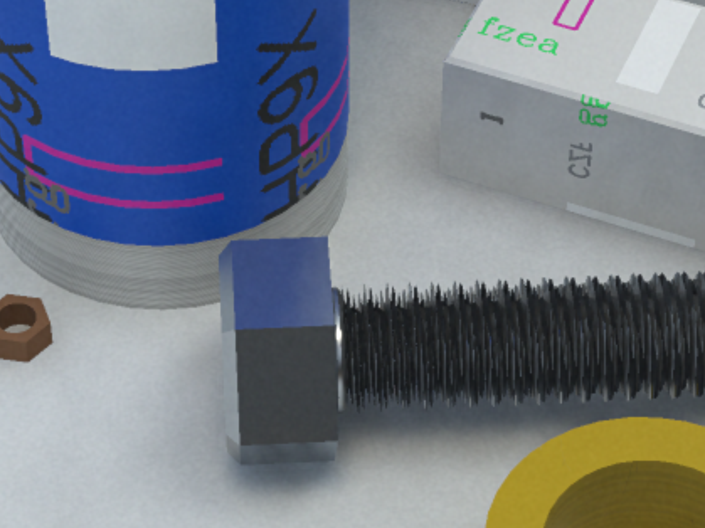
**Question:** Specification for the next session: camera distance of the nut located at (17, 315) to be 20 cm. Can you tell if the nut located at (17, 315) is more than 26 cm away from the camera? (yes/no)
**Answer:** Yes.

